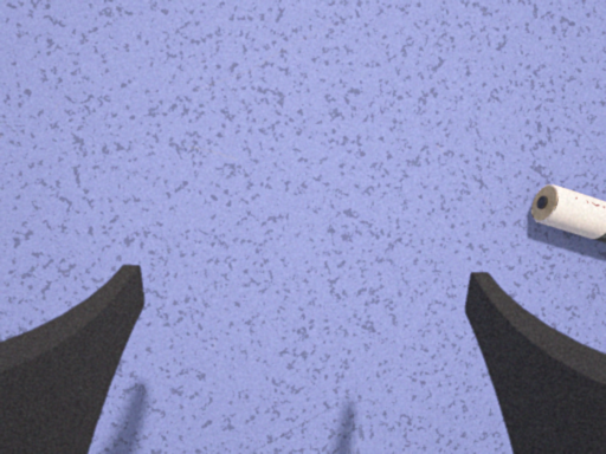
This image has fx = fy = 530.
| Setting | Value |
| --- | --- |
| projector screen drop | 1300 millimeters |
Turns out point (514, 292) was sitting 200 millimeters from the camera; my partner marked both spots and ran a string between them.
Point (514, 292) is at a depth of 200 millimeters.
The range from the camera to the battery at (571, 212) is 186 millimeters.
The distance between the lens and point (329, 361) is 188 millimeters.
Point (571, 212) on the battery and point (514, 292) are 36 millimeters apart.
